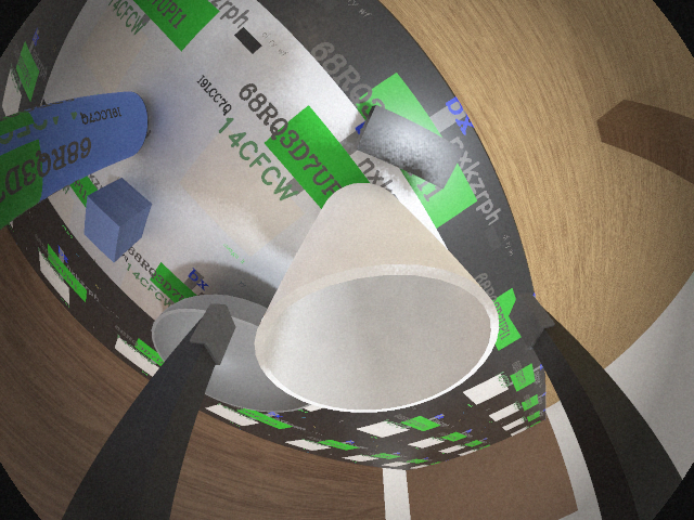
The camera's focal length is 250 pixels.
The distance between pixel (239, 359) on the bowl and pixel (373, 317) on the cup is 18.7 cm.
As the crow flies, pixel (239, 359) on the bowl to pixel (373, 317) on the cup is 18.7 cm.
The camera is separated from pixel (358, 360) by 11.4 cm.
